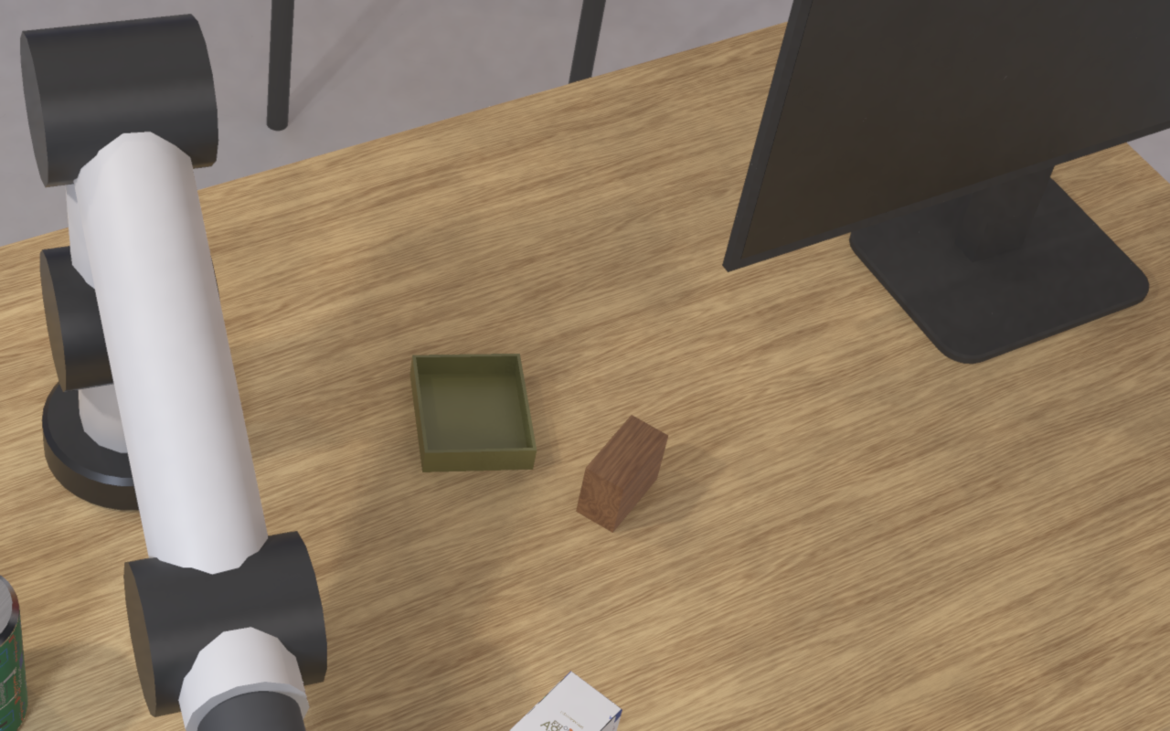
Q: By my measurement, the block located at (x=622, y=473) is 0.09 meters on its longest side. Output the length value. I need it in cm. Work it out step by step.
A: True span = 9.0 cm (your figure)
So the length is 9.0 cm.
